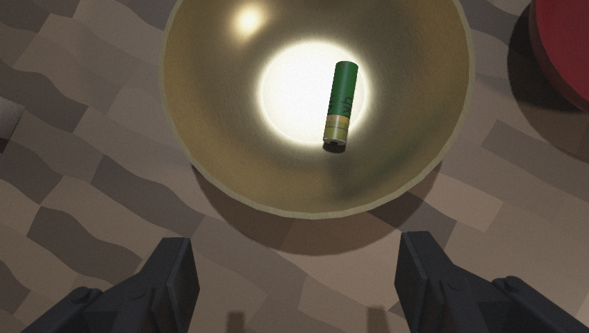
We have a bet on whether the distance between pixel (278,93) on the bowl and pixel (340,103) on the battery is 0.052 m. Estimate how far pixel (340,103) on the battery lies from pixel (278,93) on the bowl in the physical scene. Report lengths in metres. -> 0.044 m.
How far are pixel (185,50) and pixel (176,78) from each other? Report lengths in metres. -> 0.018 m.
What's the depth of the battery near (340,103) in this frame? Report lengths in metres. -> 0.215 m.
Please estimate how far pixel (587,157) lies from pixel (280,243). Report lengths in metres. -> 0.196 m.
